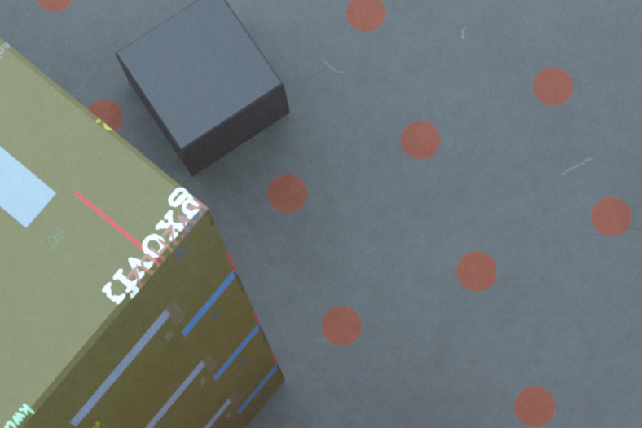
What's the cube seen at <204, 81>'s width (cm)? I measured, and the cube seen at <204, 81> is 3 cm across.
3 cm wide.

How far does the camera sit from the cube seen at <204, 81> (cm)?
The depth is 52 cm.

